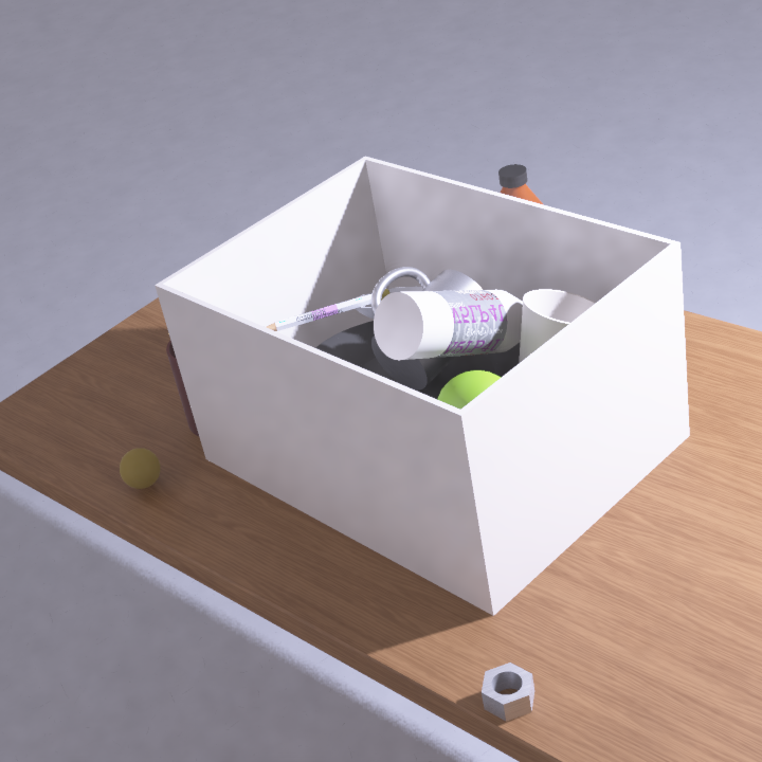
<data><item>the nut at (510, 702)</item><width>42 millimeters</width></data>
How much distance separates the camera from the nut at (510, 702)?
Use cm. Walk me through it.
True size = 4.2 cm (your figure)
Edge pixels: (482, 700), (533, 683)
Apparent size = √((533 - 482)² + (700 - 683)²) = 54 px
Focal length ≈ 1370 px
Depth = focal length · true size / apparent size = 1370 · 4.2 / 54 = 106.6 cm
